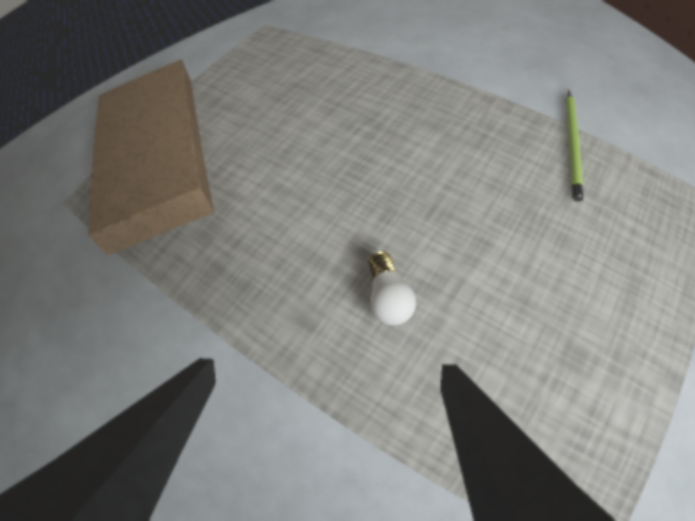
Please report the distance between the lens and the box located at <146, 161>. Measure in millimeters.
312 mm
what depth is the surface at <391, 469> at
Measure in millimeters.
215 mm
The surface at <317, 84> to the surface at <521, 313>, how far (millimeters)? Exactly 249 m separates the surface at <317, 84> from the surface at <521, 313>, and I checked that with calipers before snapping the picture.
It looks closer to 249 mm, so I'd double-check that 249 m.
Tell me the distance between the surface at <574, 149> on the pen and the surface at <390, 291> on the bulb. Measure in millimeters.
176 mm
